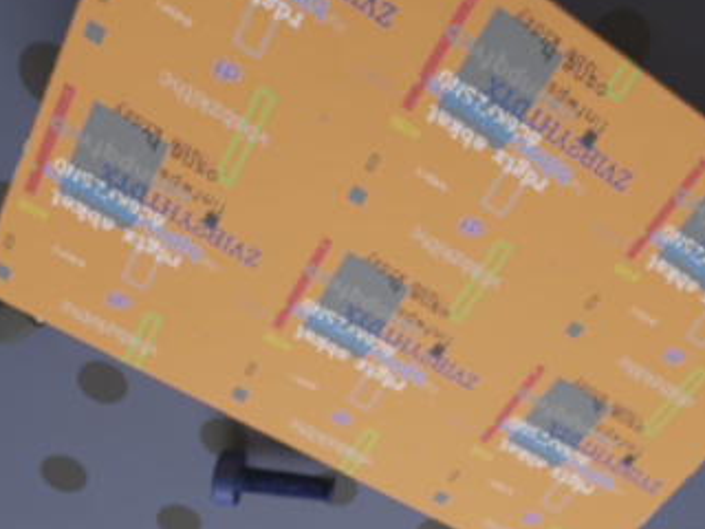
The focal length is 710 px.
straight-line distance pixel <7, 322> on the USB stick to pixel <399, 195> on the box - 176 mm
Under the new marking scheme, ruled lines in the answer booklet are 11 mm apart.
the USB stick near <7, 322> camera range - 288 mm
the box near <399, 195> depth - 190 mm
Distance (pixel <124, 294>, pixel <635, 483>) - 165 mm
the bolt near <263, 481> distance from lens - 295 mm
